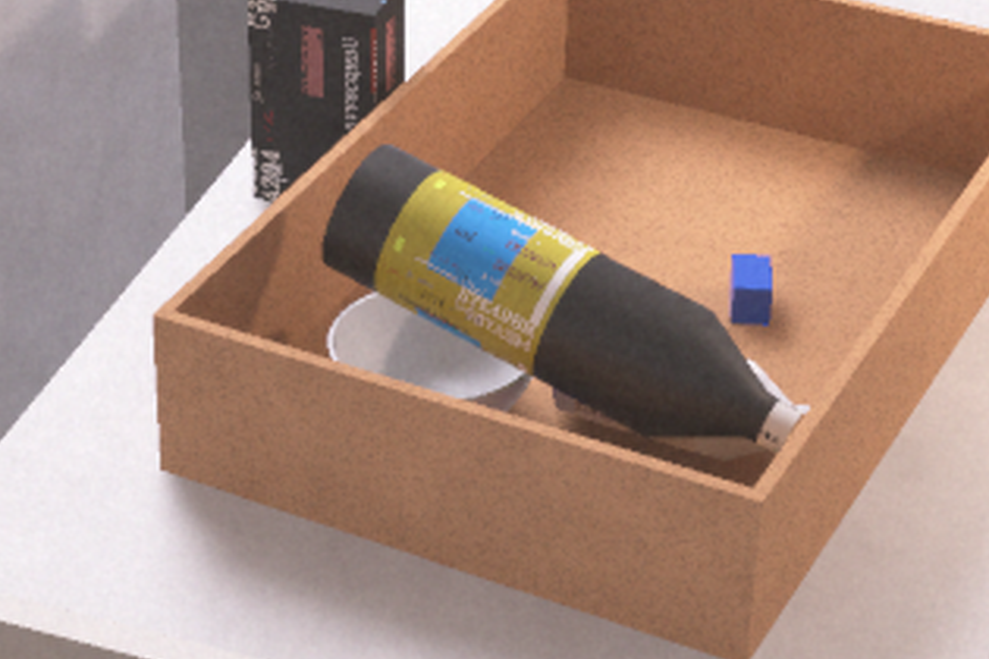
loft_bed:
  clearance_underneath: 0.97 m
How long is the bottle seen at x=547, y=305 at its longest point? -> 0.31 m.
